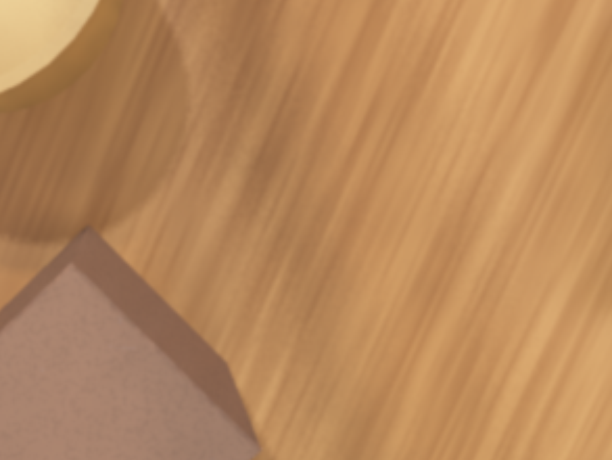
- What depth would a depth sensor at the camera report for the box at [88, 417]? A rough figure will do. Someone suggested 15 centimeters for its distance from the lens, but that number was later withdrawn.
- About 18 centimeters
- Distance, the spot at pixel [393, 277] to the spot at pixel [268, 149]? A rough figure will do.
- About 6 centimeters
